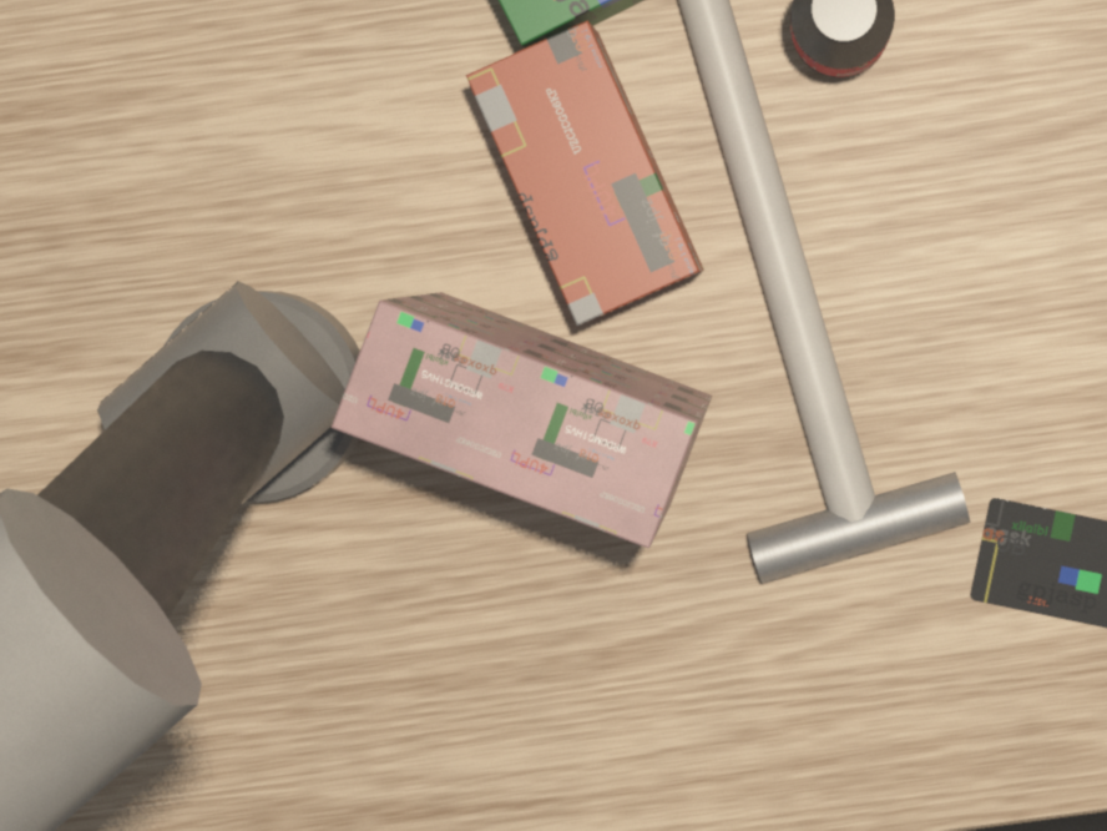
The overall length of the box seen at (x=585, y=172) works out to 0.13m.
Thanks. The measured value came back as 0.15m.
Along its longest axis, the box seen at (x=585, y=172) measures 0.15m.
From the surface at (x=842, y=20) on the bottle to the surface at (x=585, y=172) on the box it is 0.17m.
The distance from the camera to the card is 1.57m.
